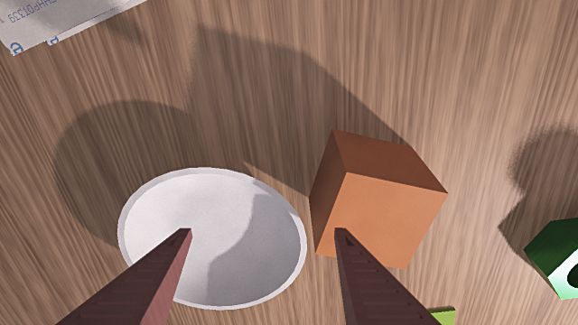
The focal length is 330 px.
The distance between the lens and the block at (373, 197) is 12 cm.
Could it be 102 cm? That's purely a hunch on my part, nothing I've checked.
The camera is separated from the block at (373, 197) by 12 cm.
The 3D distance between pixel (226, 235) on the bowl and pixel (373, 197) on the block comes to 9 cm.
